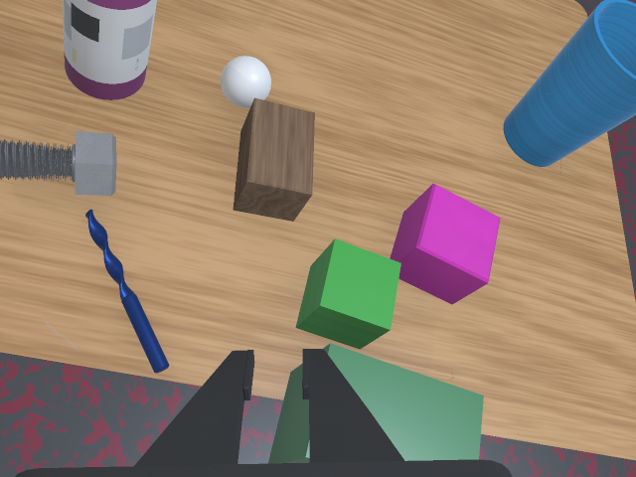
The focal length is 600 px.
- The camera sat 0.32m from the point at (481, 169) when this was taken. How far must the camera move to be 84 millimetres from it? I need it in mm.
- 236 millimetres.
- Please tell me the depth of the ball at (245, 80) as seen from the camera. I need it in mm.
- 264 millimetres.
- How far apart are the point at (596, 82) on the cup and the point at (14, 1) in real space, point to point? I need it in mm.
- 265 millimetres.
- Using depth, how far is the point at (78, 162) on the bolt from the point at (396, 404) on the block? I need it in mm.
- 142 millimetres.
